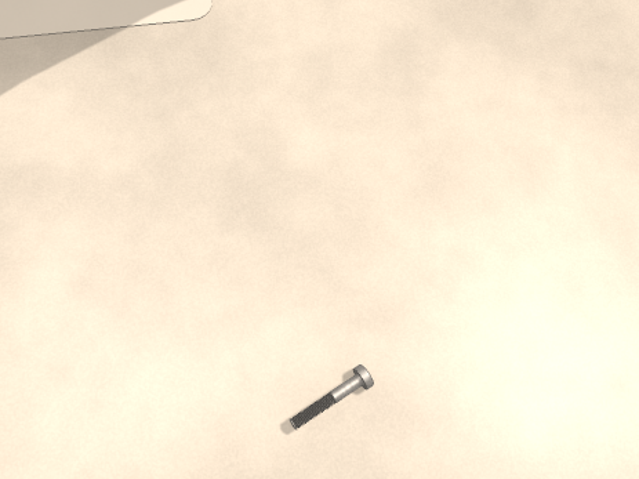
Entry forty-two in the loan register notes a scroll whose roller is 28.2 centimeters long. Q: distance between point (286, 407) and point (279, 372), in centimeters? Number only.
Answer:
1.1
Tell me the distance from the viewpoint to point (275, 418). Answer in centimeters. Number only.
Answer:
20.7
